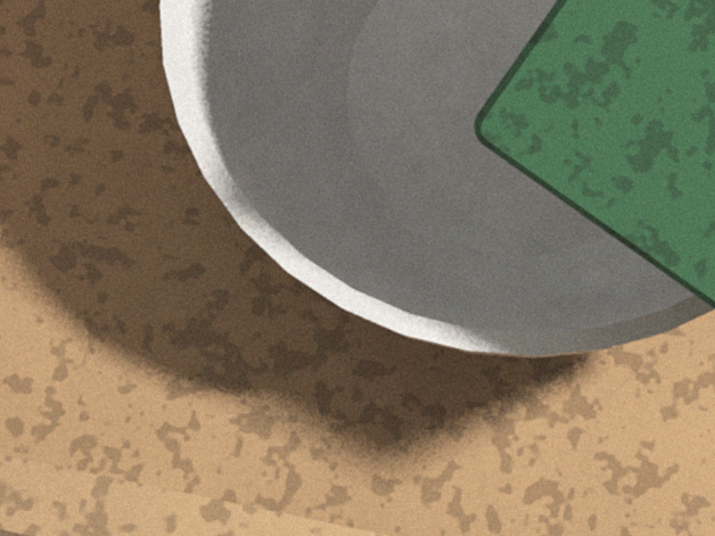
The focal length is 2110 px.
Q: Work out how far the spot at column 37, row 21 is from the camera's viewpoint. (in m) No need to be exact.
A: The depth is 0.34 m.
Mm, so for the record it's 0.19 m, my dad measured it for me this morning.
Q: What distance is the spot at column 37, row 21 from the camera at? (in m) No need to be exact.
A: 0.19 m.
